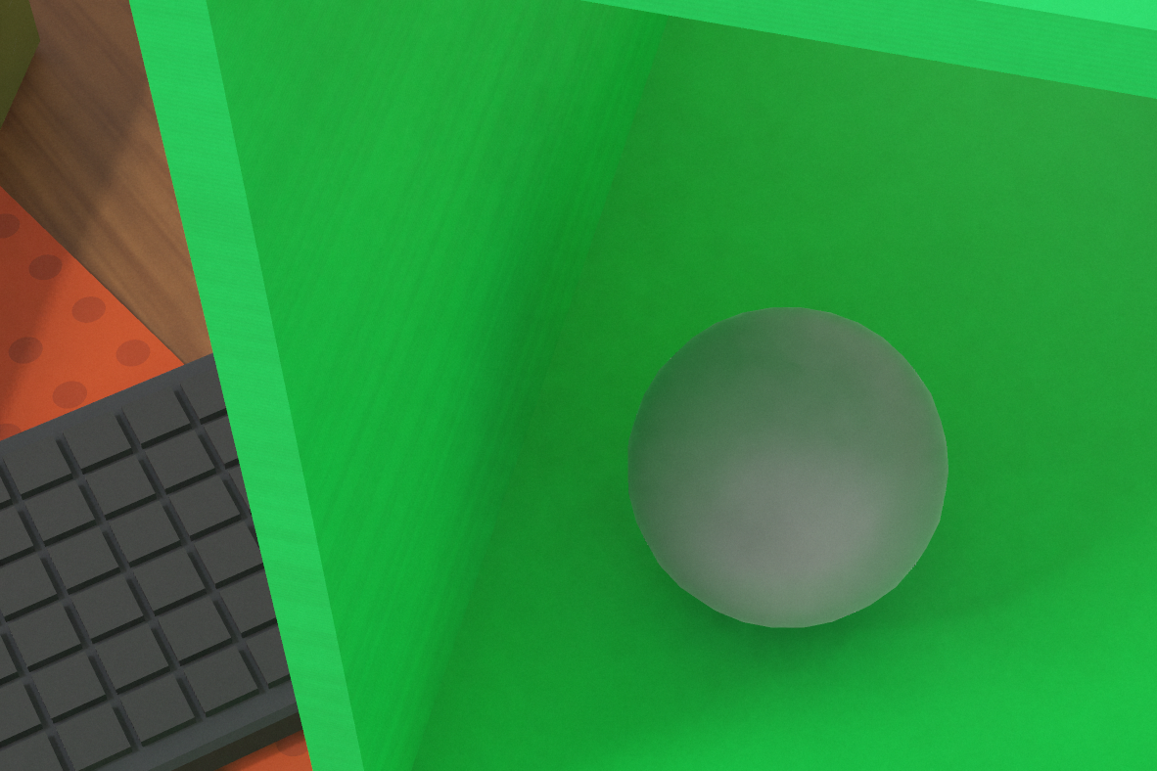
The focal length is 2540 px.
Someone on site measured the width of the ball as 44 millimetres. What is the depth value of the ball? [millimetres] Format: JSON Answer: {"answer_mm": 335}
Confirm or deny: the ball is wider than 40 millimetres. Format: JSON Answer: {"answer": true}
